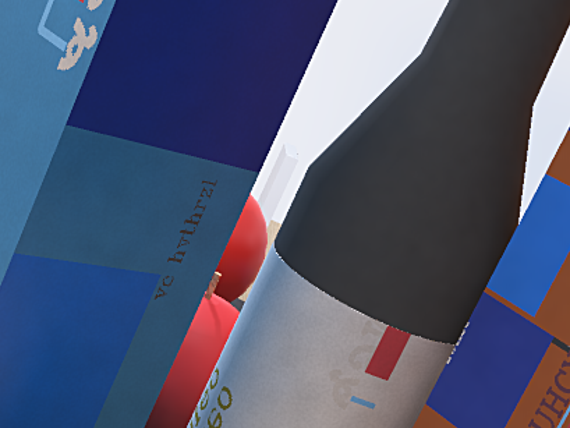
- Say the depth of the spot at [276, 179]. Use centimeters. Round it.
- 333 centimetres
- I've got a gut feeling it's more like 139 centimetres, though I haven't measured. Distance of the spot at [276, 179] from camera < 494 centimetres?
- Yes
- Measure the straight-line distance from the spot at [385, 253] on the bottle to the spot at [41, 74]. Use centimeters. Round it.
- 9 centimetres
